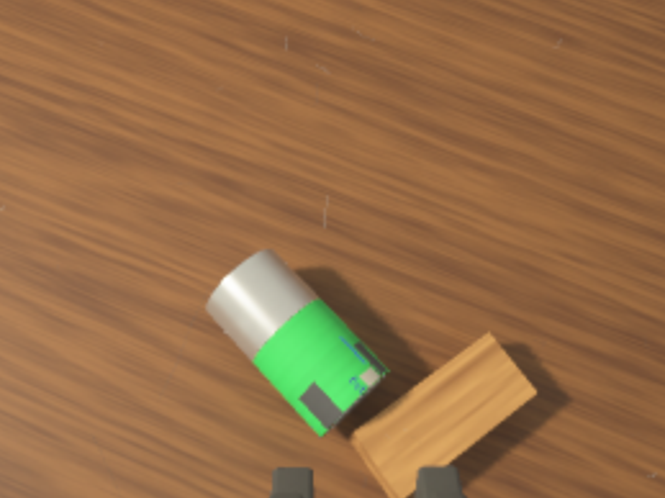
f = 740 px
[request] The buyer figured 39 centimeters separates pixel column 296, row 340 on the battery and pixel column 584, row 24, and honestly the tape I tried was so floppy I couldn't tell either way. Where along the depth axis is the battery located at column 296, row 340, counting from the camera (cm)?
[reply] 25 centimeters.
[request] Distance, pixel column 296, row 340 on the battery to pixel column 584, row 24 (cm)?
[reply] 21.5 centimeters.
